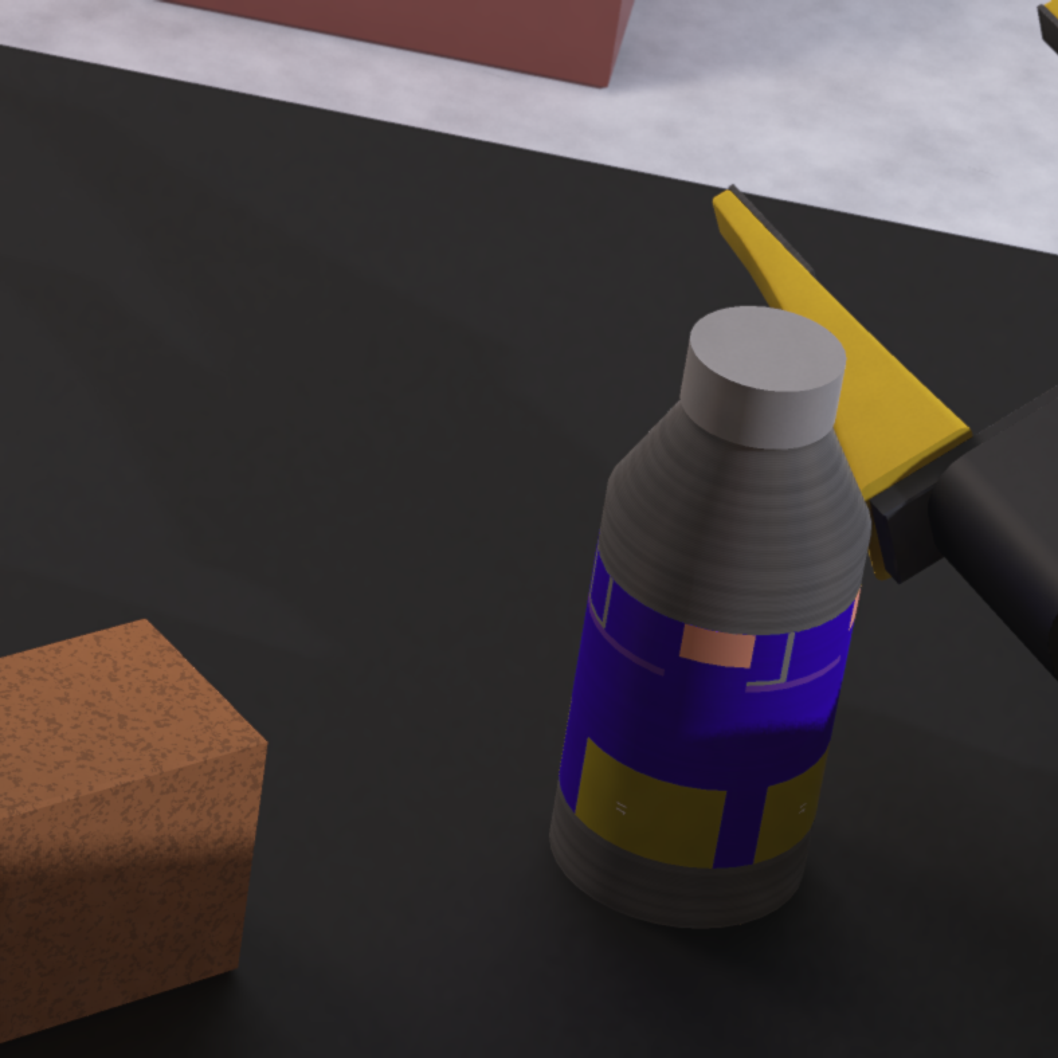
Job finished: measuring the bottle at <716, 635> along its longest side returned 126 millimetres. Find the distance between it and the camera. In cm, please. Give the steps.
True span = 12.6 cm, as given
Edges: (664, 923), (774, 309)
Span in the image = √((774 - 664)² + (923 - 309)²) = 624 px
Focal length ≈ 5780 px
Depth = focal length × true span / span in the image = 5780 × 12.6 / 624 = 116.7 cm
